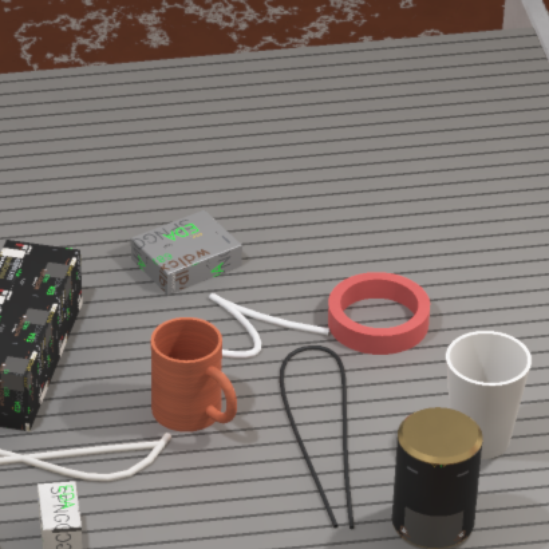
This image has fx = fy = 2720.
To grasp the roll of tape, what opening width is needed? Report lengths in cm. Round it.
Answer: About 10 cm.
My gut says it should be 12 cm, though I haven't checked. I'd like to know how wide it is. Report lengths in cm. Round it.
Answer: About 10 cm.
